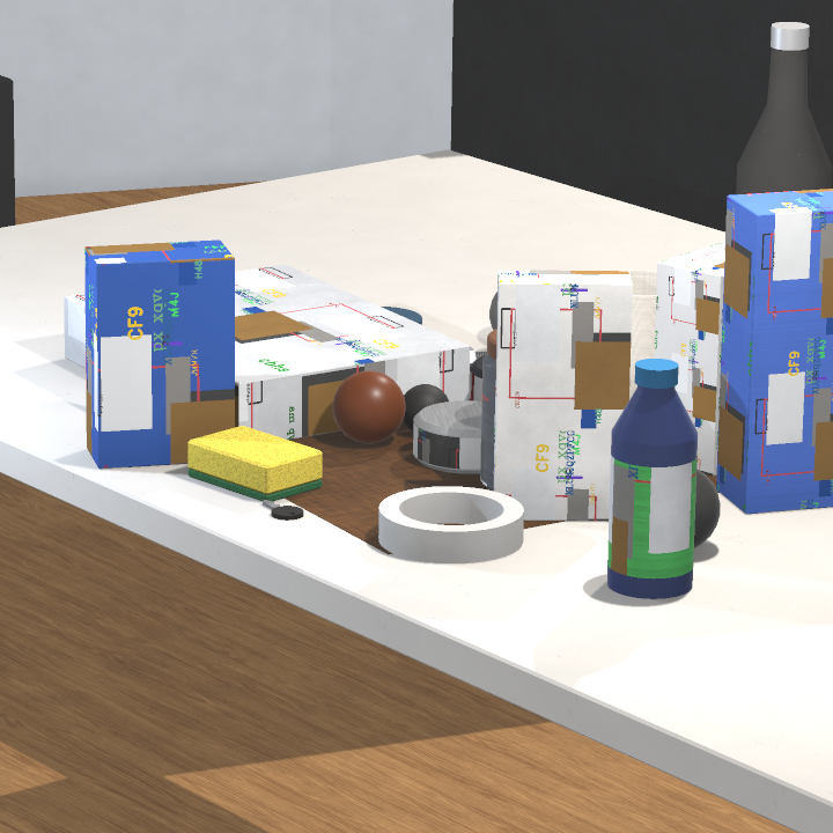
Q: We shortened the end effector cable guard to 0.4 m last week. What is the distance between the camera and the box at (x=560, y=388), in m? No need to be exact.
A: 3 m
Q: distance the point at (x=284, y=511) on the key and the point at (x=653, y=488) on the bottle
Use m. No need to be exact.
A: 0.3 m
